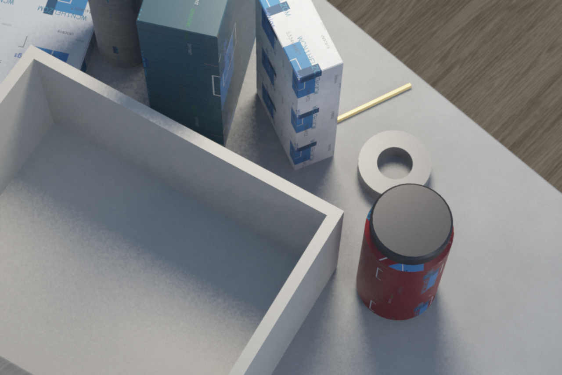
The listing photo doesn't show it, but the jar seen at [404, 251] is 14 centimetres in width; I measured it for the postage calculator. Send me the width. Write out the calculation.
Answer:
True span ≈ 14.0 cm (as stated)
No estimate is needed, so the answer is 14.0 cm.
